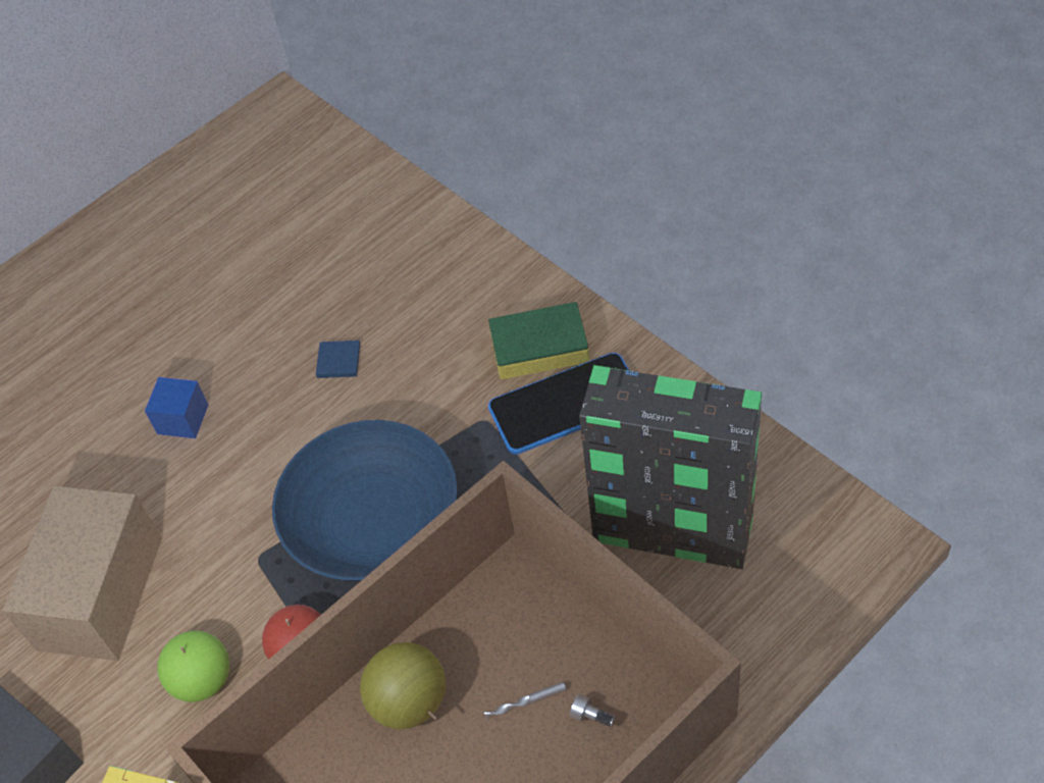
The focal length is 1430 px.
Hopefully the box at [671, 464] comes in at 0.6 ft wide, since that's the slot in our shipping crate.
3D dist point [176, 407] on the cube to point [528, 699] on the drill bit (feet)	1.7
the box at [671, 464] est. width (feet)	0.5
